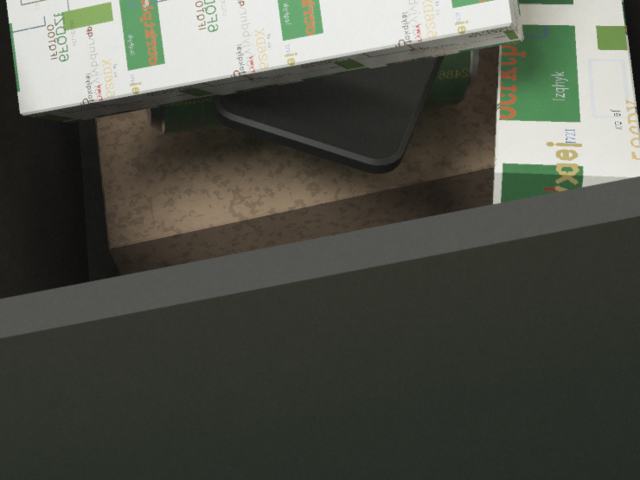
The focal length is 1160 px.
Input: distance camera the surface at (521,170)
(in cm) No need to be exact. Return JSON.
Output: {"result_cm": 37}
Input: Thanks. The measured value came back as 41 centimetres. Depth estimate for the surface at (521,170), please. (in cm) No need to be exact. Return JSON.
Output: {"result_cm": 41}
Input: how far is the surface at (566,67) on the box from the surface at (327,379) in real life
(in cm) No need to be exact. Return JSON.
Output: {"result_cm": 17}
